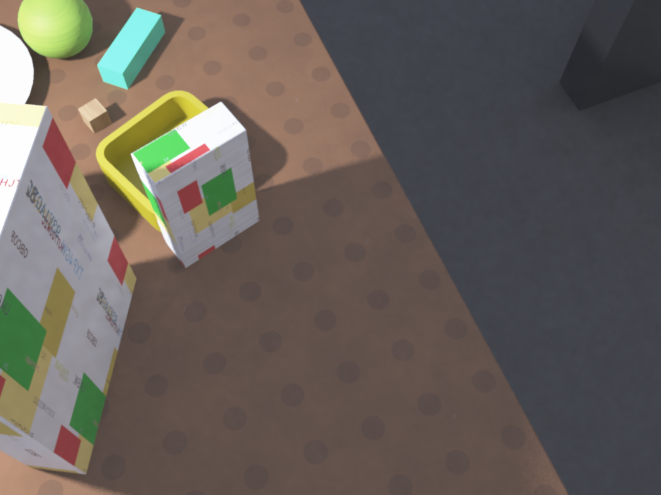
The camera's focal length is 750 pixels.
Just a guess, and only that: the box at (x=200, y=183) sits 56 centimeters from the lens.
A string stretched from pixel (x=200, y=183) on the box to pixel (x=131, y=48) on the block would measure 29 centimeters.
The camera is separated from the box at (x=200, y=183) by 68 centimeters.
